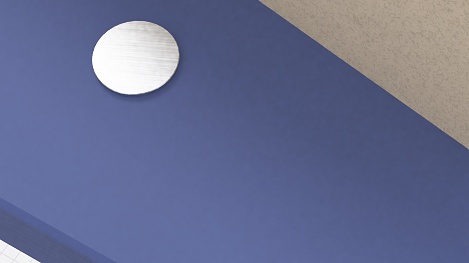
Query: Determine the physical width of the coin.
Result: 2.6 centimetres
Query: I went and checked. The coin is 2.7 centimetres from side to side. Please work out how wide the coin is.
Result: 2.7 centimetres
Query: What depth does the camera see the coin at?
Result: 51.6 centimetres
